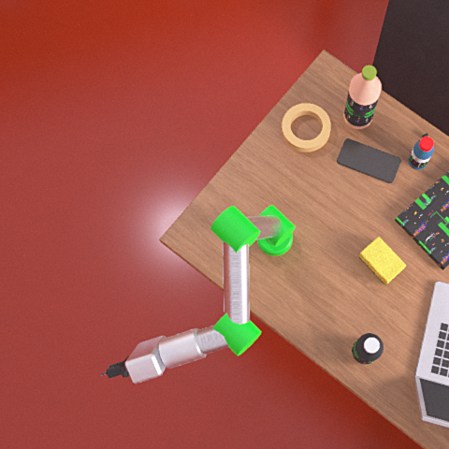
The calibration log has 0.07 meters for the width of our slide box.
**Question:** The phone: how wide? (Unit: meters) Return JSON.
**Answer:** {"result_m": 0.07}

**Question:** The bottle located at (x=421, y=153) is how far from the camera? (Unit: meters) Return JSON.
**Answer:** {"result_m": 1.54}

